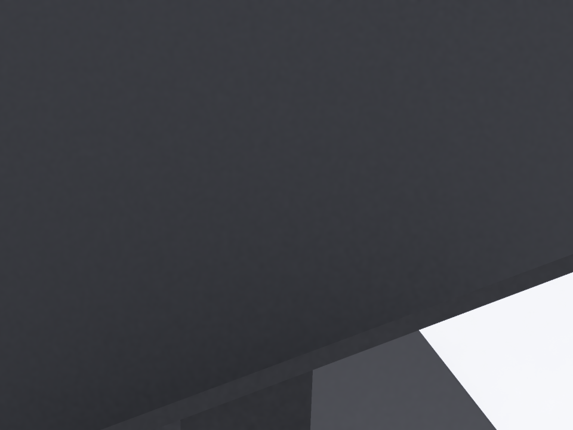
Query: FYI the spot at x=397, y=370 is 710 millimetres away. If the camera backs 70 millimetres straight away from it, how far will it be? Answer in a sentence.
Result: Going by the figure you gave, it's 780 millimetres.
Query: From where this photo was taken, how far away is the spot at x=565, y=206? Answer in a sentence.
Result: The range from the camera to the spot at x=565, y=206 is 636 millimetres.
